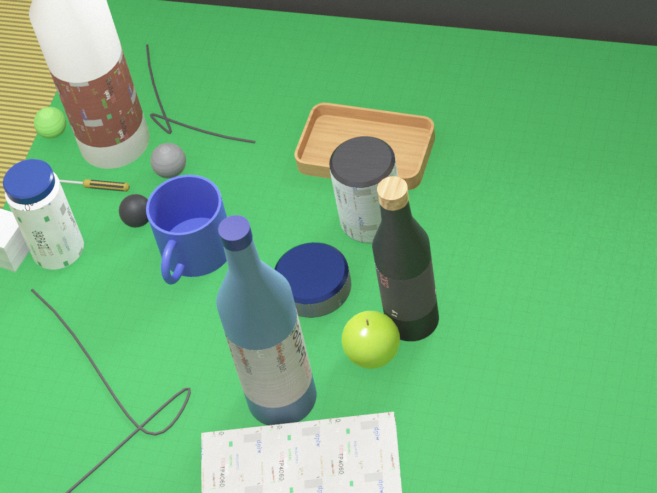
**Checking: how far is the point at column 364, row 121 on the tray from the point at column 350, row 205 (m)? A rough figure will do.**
0.2 m

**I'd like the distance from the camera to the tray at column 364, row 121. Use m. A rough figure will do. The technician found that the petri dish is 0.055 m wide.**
2 m

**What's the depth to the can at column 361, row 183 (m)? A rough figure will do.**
1.8 m

